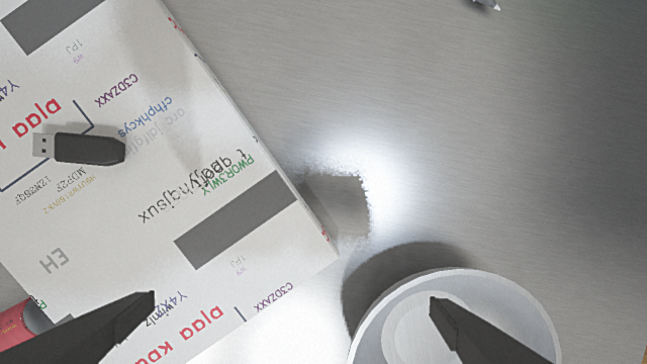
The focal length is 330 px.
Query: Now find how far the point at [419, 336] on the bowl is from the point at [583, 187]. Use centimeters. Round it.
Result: 14 cm.
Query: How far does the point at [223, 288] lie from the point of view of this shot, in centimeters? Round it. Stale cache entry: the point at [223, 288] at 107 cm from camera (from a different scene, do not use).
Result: 19 cm.
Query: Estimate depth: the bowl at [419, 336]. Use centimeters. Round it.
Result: 21 cm.
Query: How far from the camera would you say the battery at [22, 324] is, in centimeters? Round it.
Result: 17 cm.
